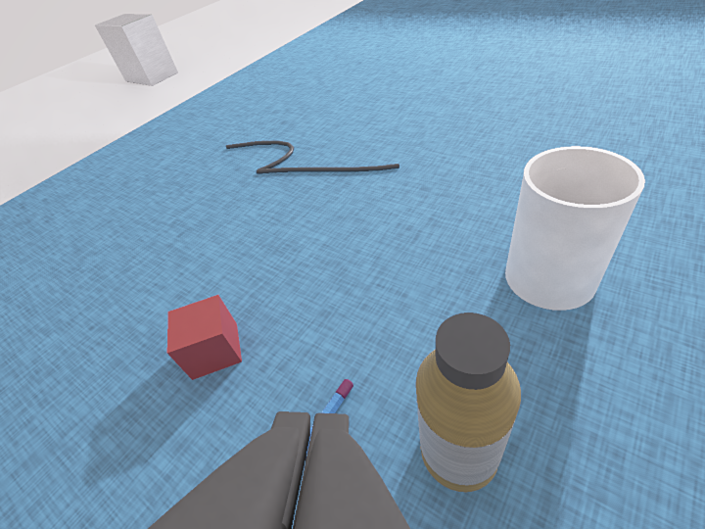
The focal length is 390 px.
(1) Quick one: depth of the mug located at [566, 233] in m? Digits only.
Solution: 0.26
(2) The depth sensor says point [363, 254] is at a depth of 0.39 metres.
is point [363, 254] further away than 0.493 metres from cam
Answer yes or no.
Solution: no
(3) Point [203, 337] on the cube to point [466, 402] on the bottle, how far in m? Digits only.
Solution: 0.206
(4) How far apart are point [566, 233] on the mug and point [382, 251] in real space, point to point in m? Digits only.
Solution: 0.172
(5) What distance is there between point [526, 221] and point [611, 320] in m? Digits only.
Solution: 0.106
